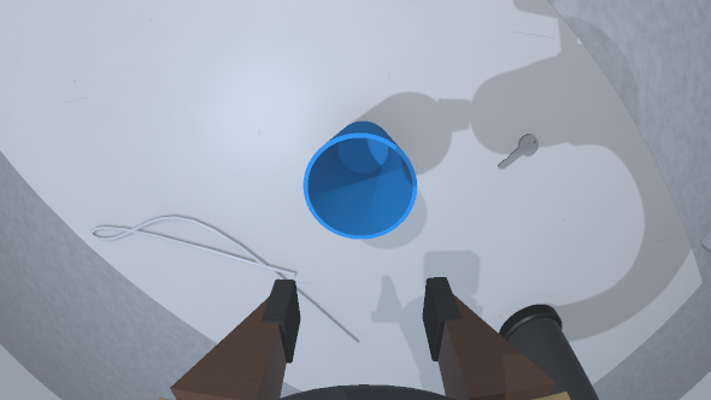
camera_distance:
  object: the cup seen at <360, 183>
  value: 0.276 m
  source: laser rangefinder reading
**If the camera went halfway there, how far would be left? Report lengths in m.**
0.138 m.

